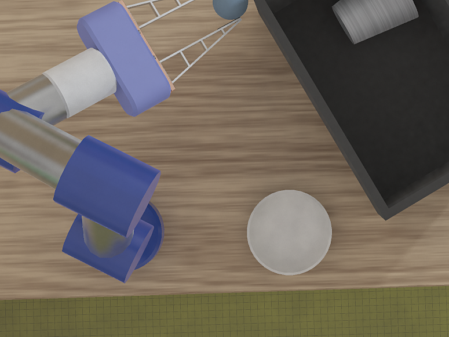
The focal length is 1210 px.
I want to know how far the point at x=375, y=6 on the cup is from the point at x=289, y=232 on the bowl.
About 0.31m
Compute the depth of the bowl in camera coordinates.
About 1.55m
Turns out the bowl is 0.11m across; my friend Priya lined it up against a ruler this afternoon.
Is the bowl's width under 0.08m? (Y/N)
N
